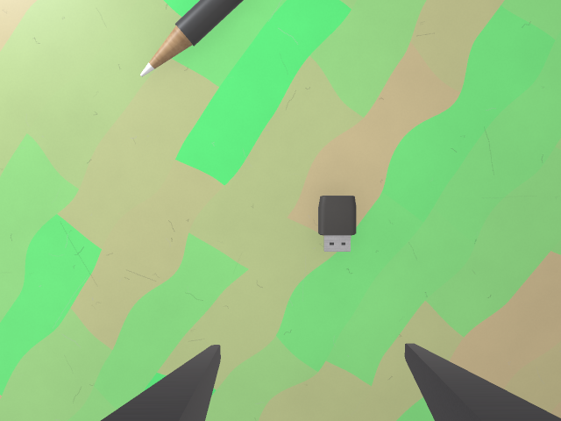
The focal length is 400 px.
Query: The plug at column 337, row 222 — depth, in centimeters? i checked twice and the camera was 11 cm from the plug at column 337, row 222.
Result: 11 cm
